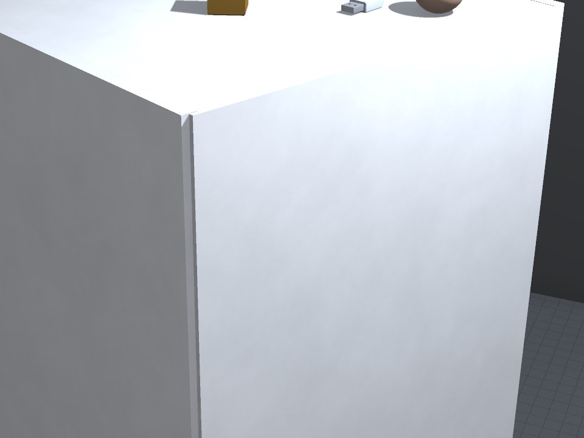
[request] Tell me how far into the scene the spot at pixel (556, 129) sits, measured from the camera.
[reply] ~1.406 m.
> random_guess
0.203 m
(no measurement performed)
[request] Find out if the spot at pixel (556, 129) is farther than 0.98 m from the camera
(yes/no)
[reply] Yes.
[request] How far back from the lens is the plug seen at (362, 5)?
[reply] ~0.854 m.
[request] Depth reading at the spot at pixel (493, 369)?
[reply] ~0.993 m.
